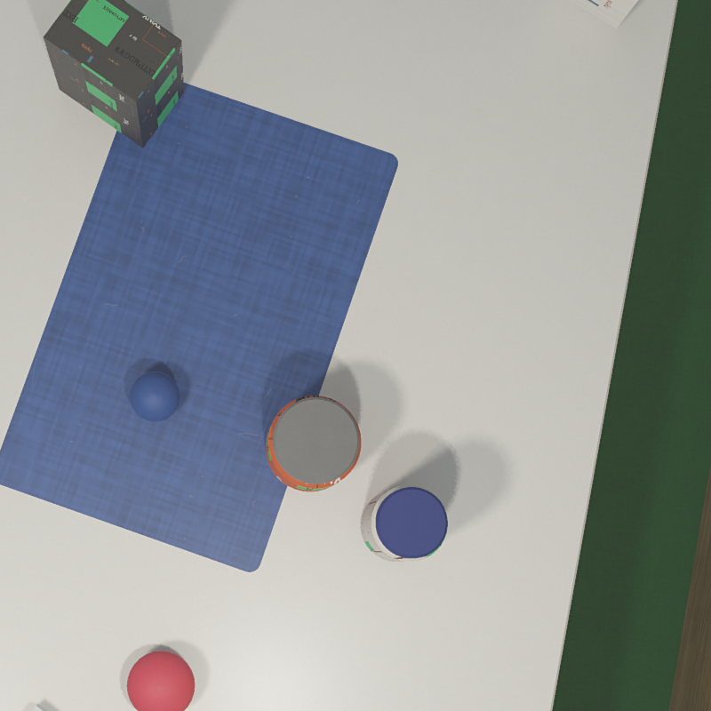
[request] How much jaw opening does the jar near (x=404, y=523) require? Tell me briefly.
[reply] About 0.06 m.
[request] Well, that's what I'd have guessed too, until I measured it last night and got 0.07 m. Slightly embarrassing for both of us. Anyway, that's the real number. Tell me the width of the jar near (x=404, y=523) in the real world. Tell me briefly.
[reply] It's 0.07 m.
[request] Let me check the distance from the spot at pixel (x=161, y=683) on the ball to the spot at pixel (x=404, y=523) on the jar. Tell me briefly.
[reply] Straight line: 0.29 m.
